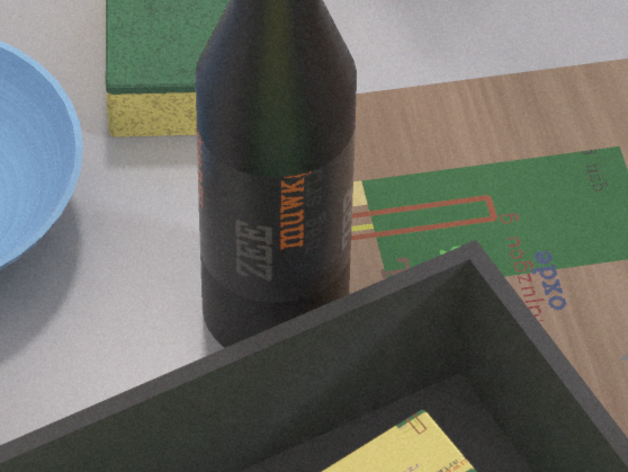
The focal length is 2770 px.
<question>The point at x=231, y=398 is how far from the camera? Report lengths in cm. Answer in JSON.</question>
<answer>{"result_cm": 103.5}</answer>
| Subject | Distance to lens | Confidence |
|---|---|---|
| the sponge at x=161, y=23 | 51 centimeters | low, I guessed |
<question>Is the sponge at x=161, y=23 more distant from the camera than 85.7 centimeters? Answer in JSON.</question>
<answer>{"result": true}</answer>
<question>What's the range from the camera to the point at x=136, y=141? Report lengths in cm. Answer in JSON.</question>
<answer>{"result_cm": 118.9}</answer>
